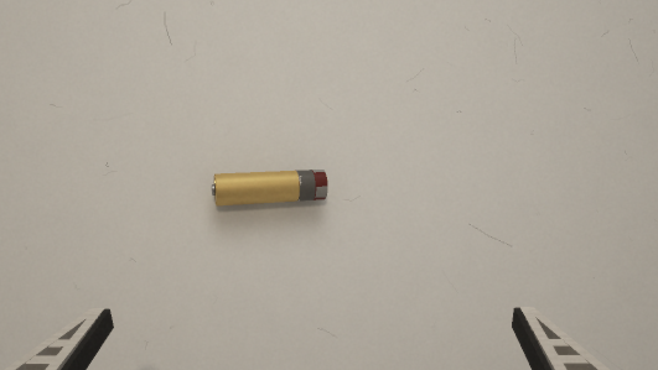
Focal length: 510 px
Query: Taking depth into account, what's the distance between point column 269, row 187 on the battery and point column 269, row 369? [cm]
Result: Looks like 7.8cm.
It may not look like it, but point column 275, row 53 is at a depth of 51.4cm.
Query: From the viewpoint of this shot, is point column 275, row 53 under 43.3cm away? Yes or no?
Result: No
